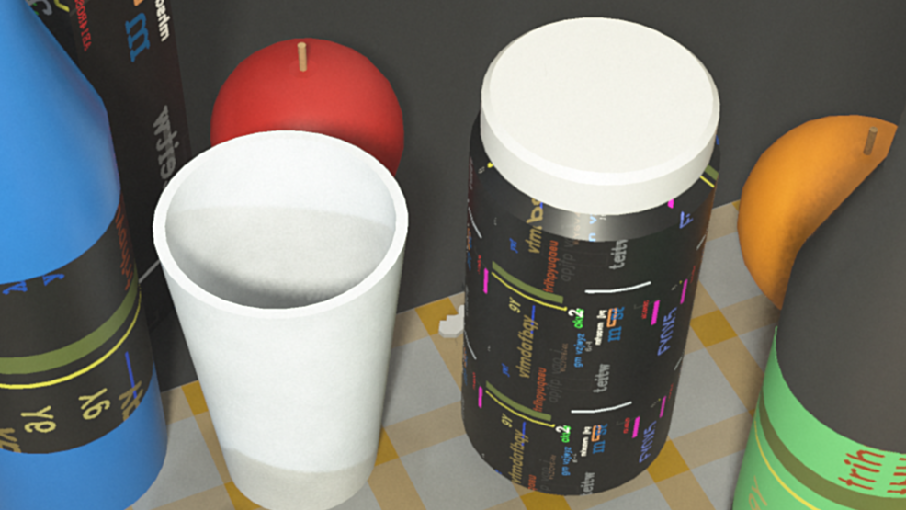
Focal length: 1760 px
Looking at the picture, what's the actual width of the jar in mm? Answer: The jar: about 65 mm.
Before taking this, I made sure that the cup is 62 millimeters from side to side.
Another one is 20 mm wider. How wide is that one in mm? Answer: That comes to 82 mm.
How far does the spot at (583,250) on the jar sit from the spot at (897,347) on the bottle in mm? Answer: 91 mm
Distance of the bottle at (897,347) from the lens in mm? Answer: 401 mm from the camera.
